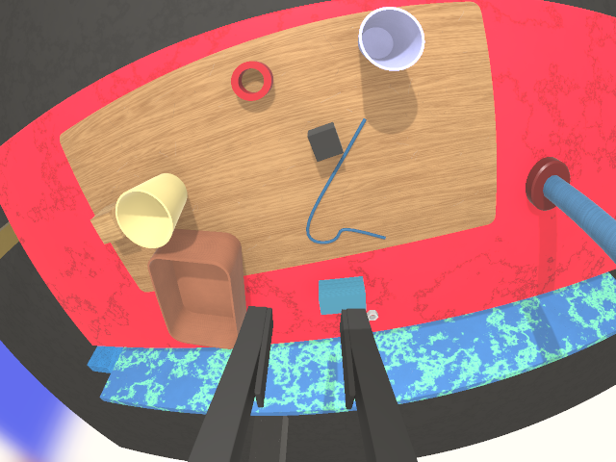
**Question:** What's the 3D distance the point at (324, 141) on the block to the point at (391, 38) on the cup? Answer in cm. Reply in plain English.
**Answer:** Roughly 15.7 cm.

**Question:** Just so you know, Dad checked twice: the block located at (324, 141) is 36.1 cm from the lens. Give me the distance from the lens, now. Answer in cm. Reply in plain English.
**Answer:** That's given as 36.1 cm.

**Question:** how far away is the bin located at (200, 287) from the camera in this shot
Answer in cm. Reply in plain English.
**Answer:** The camera is 53.2 cm from the bin located at (200, 287).

